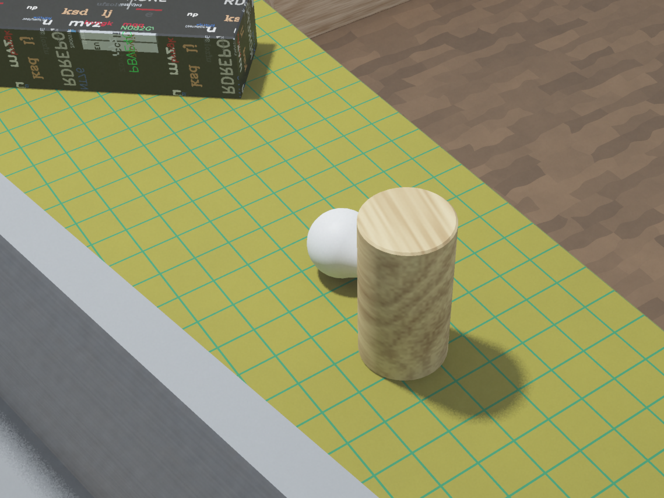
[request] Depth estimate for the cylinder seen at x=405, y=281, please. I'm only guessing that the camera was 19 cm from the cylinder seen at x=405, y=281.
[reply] Roughly 33.9 cm.
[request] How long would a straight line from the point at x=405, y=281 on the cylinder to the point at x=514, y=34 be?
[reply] About 180 cm apart.
